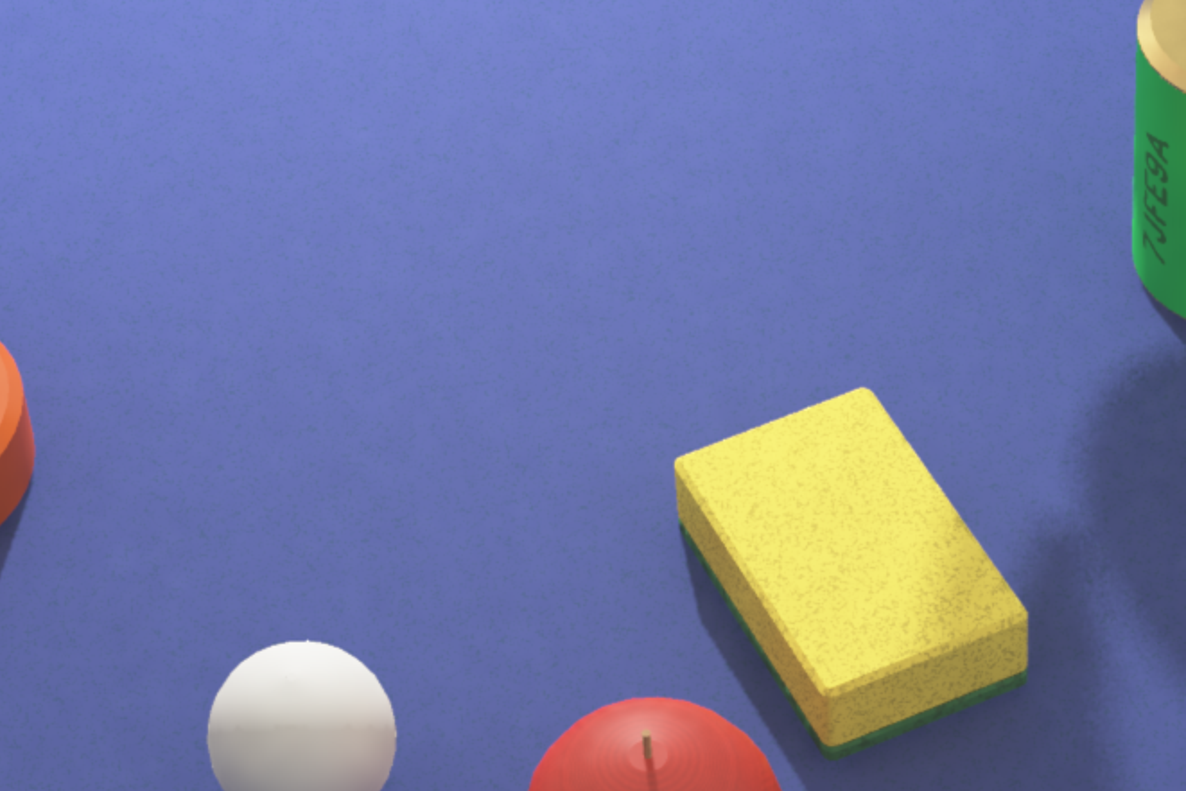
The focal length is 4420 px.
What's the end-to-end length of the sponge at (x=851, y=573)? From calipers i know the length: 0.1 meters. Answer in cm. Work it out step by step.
True span = 10.0 cm (your figure)
So the length is 10.0 cm.
